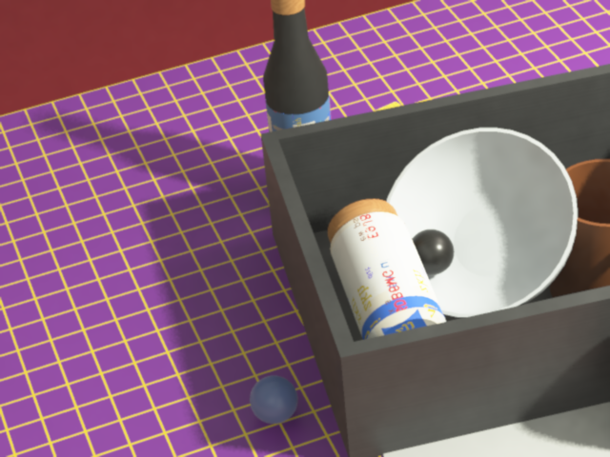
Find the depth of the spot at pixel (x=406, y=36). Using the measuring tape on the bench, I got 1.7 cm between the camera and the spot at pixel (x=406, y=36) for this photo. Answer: That 1.7 cm doesn't fit this picture. I'd estimate 1.73 metres.
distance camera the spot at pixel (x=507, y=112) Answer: 1.44 metres.
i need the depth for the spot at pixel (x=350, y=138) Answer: 1.42 metres.
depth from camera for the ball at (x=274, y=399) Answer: 1.28 metres.
